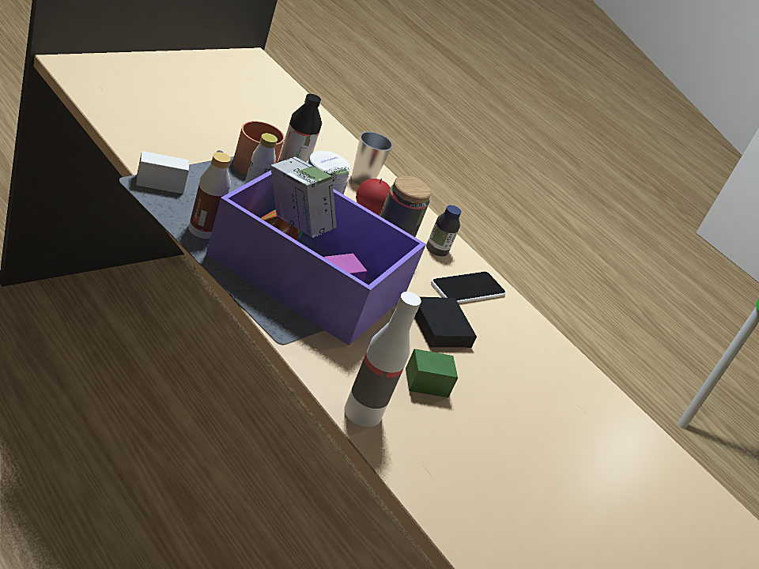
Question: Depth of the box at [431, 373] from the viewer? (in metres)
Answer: 1.62 m

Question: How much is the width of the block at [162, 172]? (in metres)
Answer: 0.09 m

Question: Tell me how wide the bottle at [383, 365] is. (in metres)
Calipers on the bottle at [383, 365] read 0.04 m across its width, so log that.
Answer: 0.04 m

